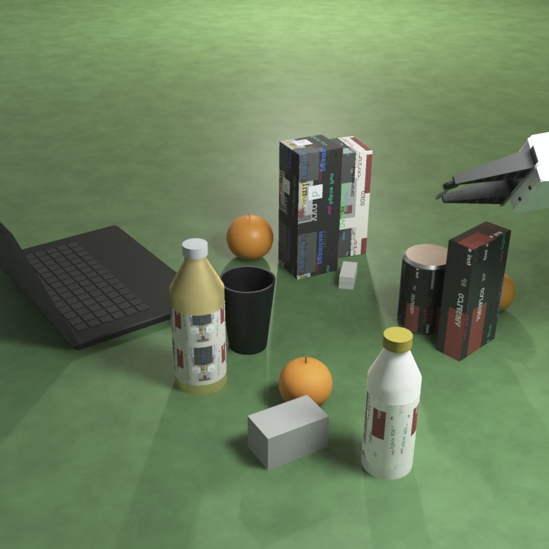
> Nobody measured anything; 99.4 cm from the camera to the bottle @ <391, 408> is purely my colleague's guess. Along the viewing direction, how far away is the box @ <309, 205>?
126.3 cm
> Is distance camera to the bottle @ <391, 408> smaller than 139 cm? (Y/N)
Y
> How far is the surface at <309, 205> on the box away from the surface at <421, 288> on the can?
22.9 cm
